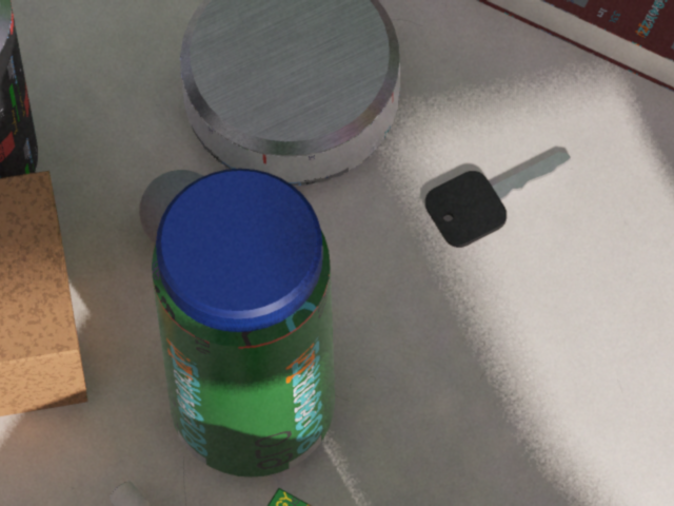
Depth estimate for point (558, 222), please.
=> 1.46 meters
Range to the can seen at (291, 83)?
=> 1.44 meters
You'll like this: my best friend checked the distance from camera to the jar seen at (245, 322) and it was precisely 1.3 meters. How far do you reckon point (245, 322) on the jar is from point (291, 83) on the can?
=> 0.19 meters
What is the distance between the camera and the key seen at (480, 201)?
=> 1.47 meters
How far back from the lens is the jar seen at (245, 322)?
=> 1.3 meters
